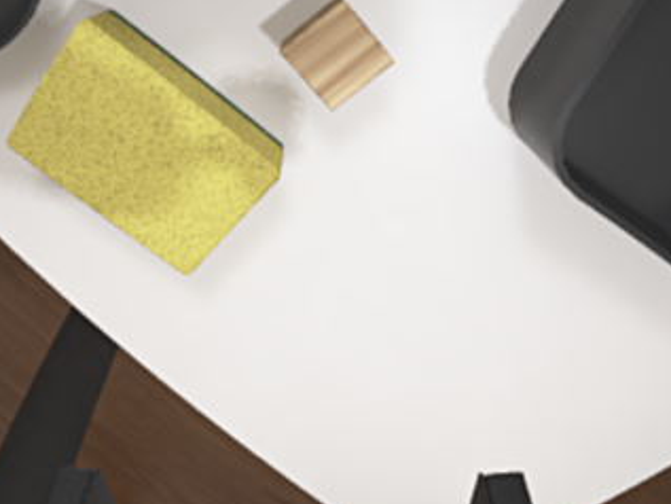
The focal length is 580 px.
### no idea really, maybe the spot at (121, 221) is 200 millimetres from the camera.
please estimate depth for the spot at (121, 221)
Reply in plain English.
The depth is 258 millimetres.

